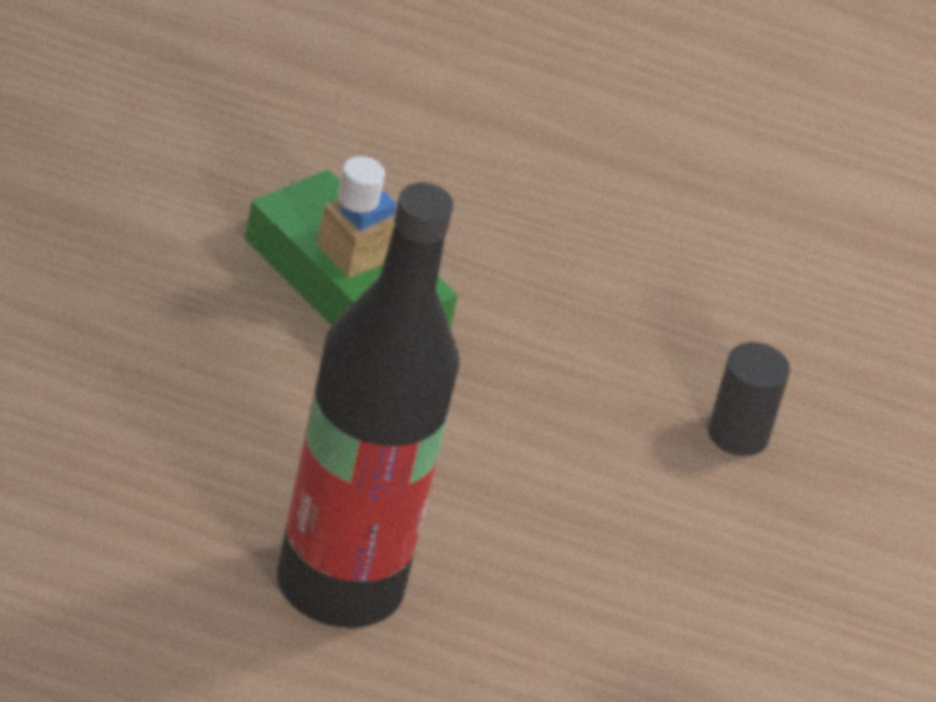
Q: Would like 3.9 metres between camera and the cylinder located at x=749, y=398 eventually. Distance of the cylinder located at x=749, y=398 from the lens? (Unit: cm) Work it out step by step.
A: Real size ≈ 3.7 cm
Edges: (719, 390), (778, 407)
Apparent size = sqrt((778 - 719)^2 + (407 - 390)^2) = 61 px
Focal length ≈ 5030 px
Distance = focal length * real size / apparent size = 5030 * 3.7 / 61 = 305.1 cm
